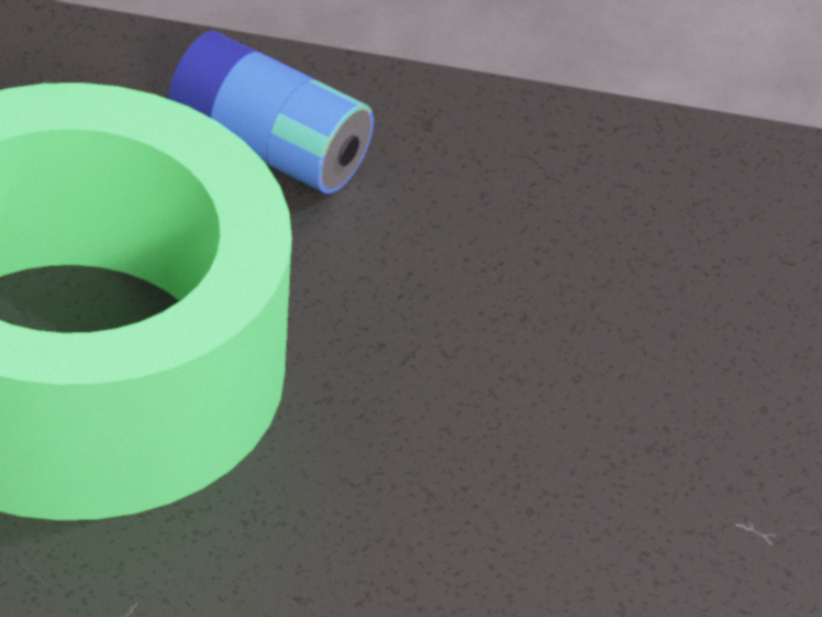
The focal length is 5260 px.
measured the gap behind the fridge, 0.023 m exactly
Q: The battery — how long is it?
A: 0.06 m
